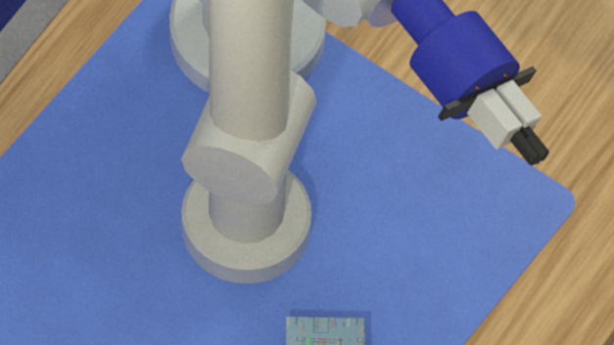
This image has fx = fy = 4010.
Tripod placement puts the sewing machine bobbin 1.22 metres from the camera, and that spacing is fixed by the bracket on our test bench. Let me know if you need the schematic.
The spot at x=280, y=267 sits 3.59 metres from the camera.
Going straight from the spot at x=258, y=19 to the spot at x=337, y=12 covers 0.29 metres.
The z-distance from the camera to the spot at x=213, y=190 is 3.48 metres.
